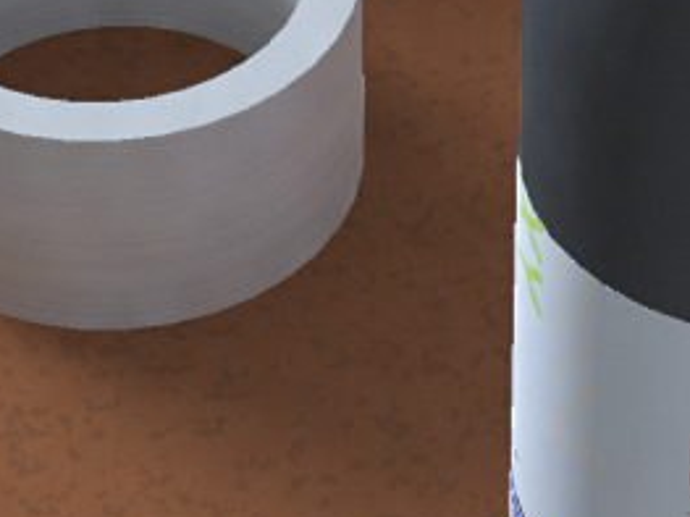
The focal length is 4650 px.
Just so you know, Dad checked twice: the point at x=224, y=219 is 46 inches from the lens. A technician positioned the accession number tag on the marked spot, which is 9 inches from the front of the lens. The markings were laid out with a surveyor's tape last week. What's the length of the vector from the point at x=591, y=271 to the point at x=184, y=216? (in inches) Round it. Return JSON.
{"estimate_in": 11}
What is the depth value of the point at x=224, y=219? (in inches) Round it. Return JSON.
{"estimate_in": 46}
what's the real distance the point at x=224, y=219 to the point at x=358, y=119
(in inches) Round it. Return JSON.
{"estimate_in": 2}
